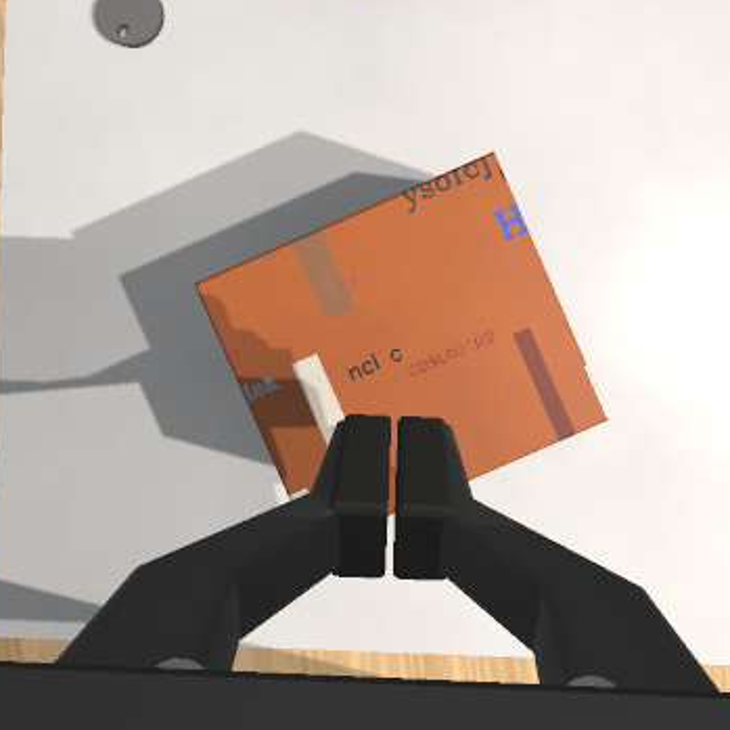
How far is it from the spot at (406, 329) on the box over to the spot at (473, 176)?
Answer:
Roughly 3.7 centimetres
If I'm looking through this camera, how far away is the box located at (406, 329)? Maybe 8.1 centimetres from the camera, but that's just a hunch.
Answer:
Roughly 13.7 centimetres
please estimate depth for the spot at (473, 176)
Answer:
Roughly 13.1 centimetres
